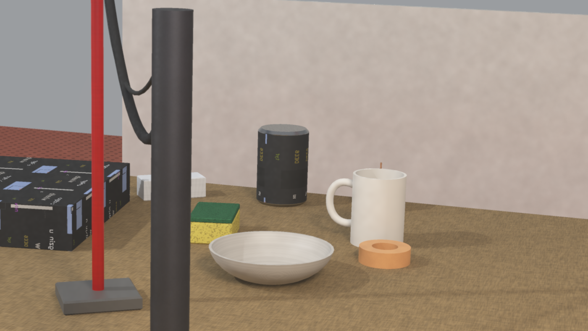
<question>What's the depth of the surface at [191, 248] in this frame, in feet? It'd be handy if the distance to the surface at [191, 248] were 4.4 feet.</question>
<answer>About 4.7 feet from the camera.</answer>
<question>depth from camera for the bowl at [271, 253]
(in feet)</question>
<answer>Close to 4.5 feet.</answer>
